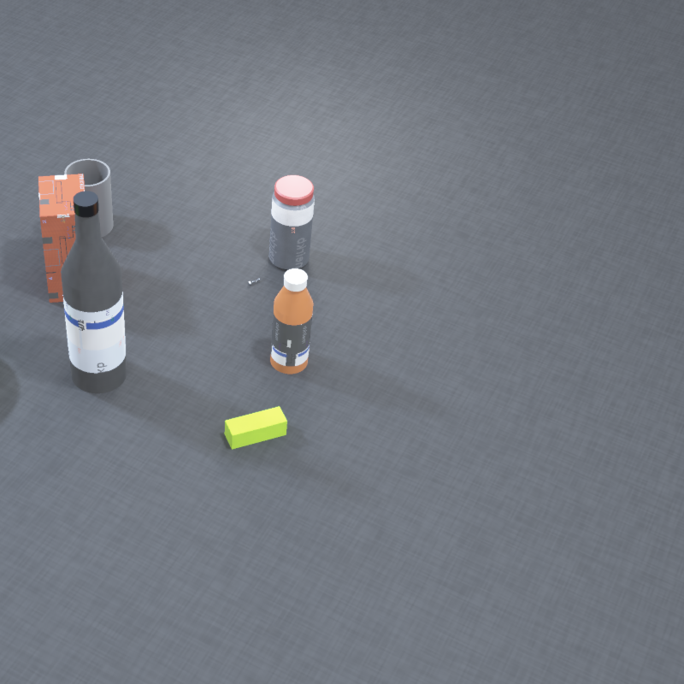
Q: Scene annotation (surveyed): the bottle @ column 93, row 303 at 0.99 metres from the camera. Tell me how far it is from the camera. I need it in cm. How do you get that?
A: Depth ≈ 99.0 cm, as given
No estimate is needed, so the answer is 99.0 cm.
